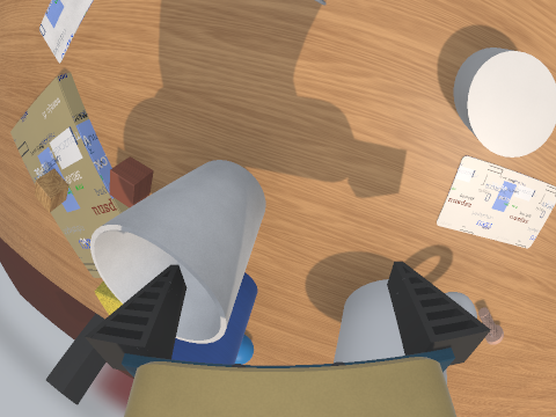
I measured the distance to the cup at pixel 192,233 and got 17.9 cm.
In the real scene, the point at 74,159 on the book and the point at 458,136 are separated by 41.9 cm, point to point.
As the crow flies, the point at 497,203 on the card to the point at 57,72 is 51.1 cm.
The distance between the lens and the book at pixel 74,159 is 31.6 cm.
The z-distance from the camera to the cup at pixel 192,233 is 17.9 cm.
